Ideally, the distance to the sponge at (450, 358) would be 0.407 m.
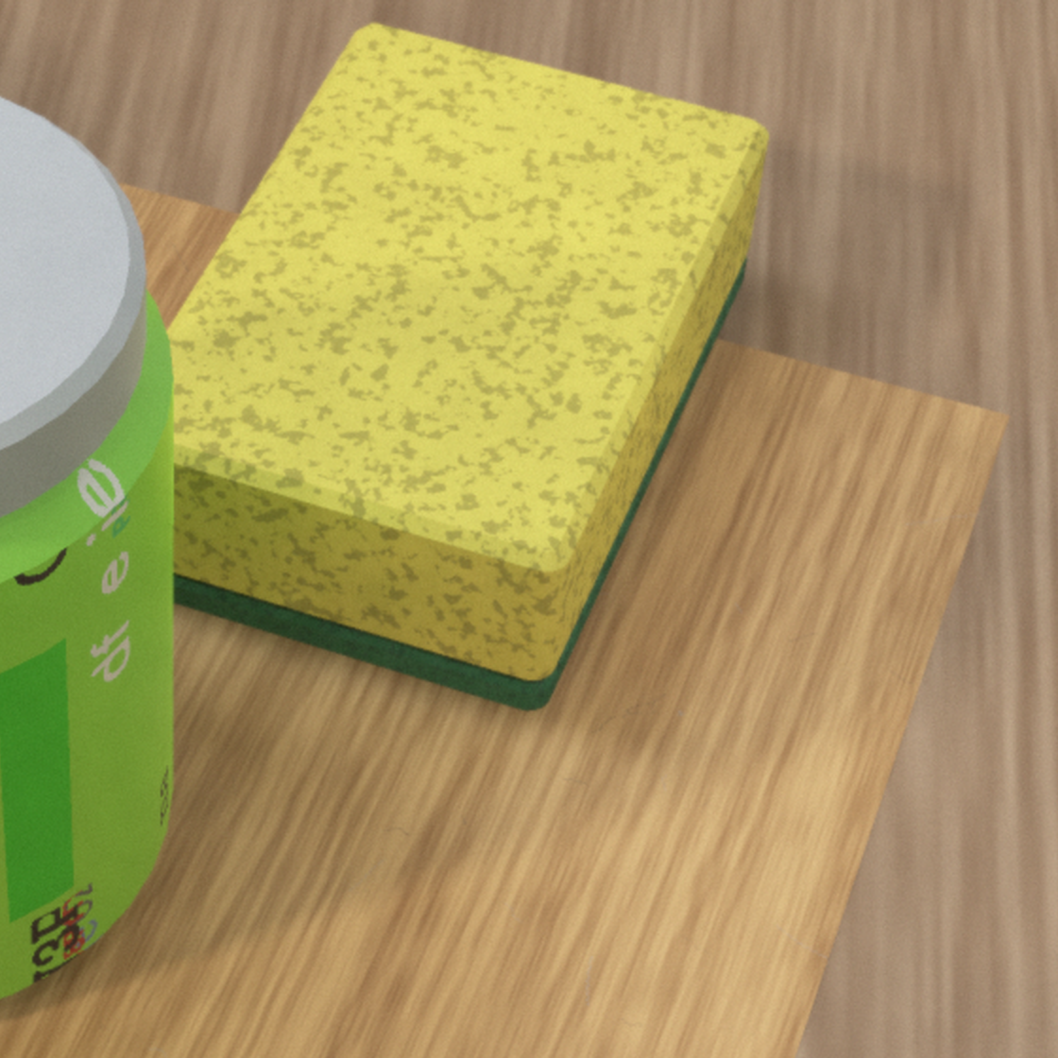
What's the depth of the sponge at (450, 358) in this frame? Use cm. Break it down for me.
True size ≈ 8.0 cm
Endpoints: (198, 280), (675, 426)
Size in pixels = √((675 - 198)² + (426 - 280)²) = 499 px
Focal length ≈ 3230 px
Distance from the camera = focal length × true size / size in pixels = 3230 × 8.0 / 499 = 51.8 cm
